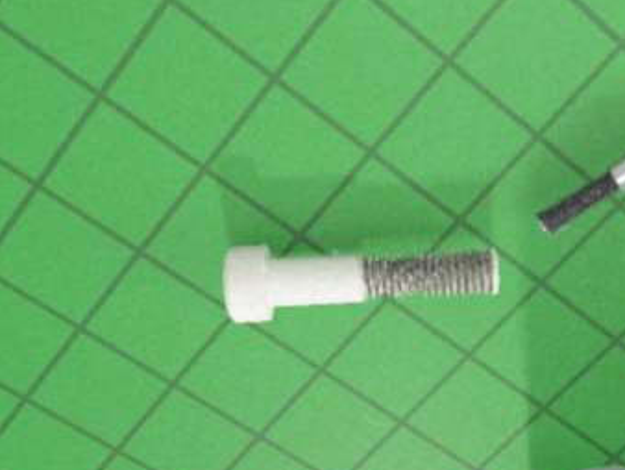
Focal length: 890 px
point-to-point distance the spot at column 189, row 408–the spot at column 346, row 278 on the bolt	9 cm
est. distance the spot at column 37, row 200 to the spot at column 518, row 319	16.8 cm
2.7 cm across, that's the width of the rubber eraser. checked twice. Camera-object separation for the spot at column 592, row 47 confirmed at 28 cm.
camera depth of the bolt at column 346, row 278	29.8 cm
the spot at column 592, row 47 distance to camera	28 cm
